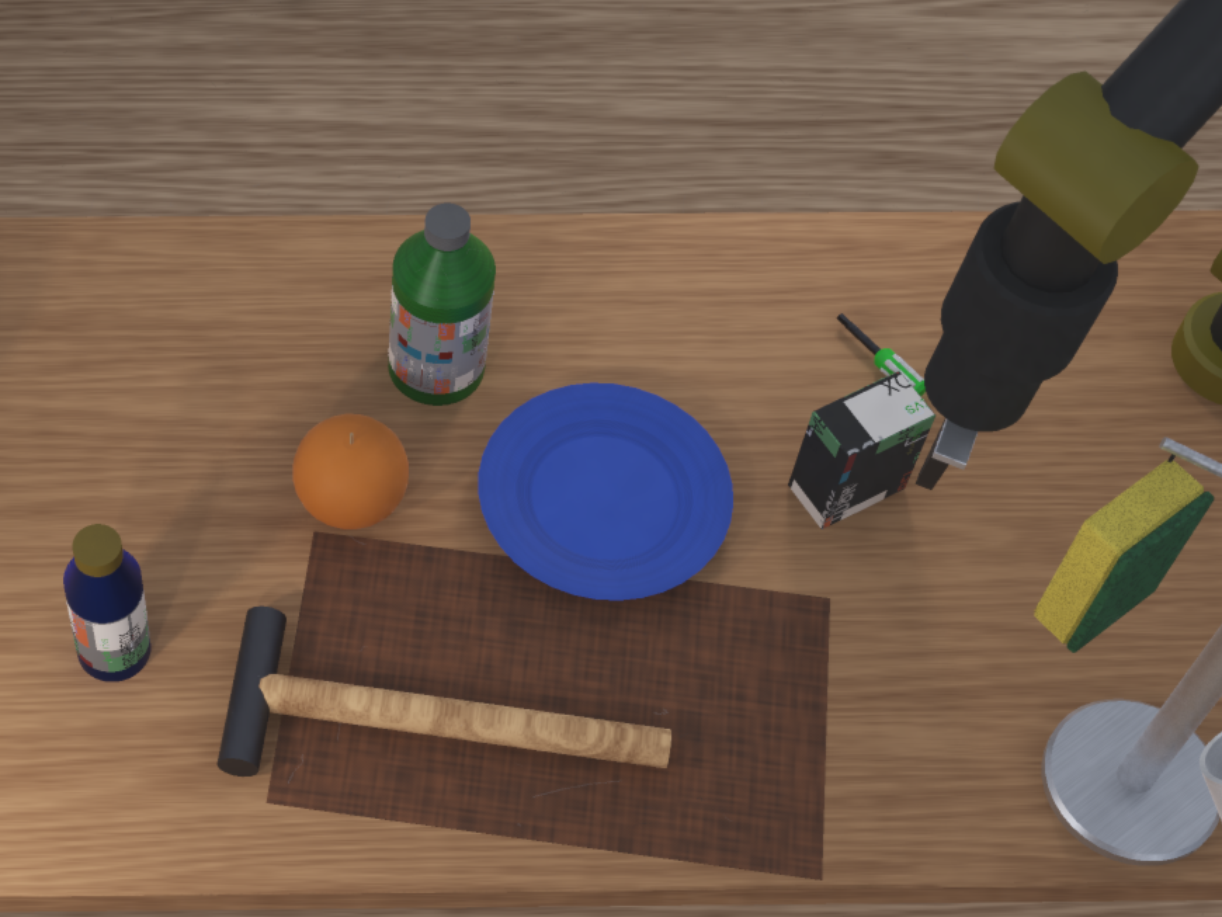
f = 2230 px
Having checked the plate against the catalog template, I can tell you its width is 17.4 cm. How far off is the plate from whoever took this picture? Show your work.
True size = 17.4 cm (your figure)
Edge pixels: (478, 492), (732, 492)
Apparent size = 732 - 478 = 254 px
Distance from the camera = focal length * true size / apparent size = 2230 * 17.4 / 254 = 152.8 cm
